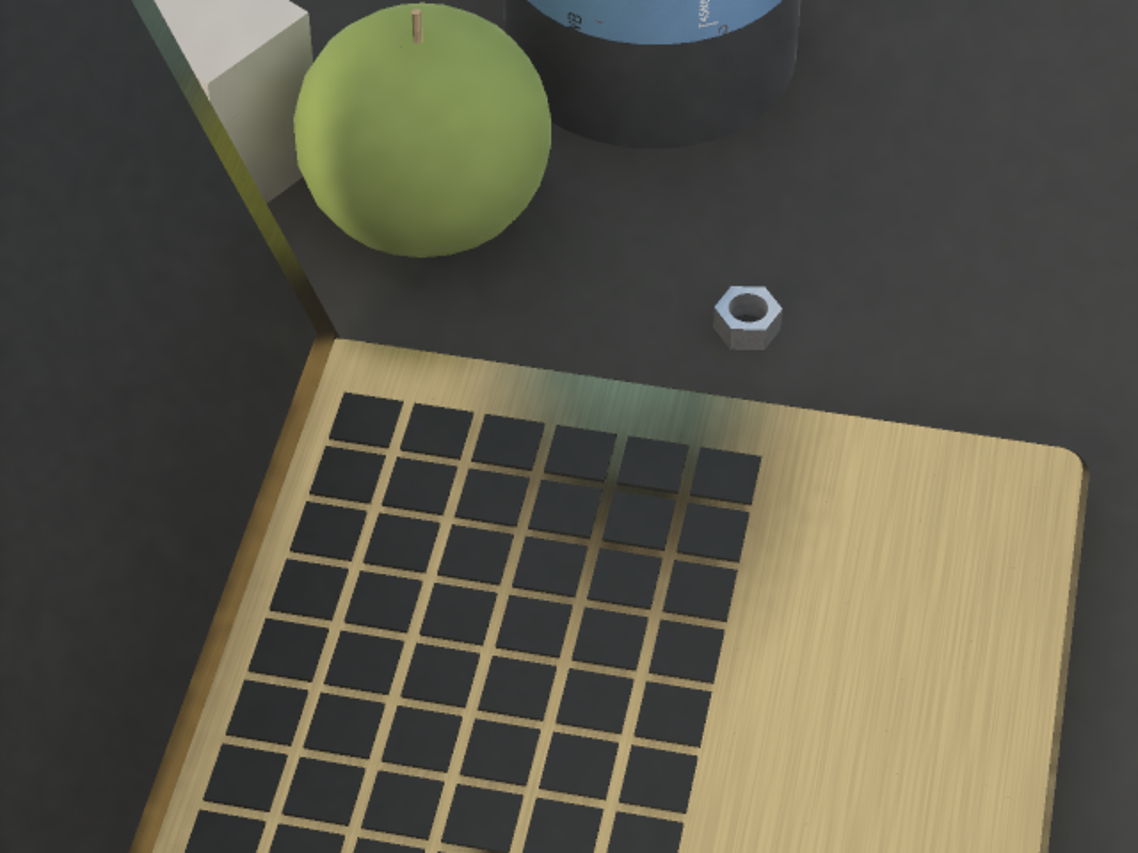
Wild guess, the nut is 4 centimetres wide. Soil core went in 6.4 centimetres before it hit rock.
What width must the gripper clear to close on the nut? 1.8 centimetres
